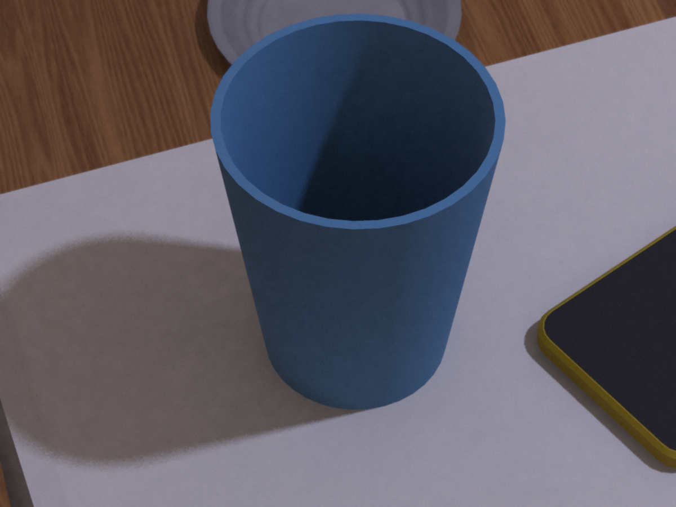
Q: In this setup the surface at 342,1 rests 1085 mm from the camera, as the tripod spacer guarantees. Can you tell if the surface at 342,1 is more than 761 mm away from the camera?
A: yes
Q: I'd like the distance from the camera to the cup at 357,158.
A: ~483 mm
